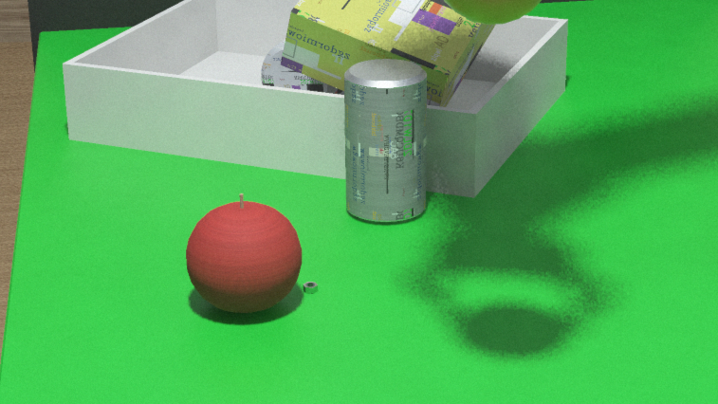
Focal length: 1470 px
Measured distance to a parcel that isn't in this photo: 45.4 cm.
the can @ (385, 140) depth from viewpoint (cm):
115.7
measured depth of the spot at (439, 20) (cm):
128.1
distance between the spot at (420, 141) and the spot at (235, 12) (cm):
48.9
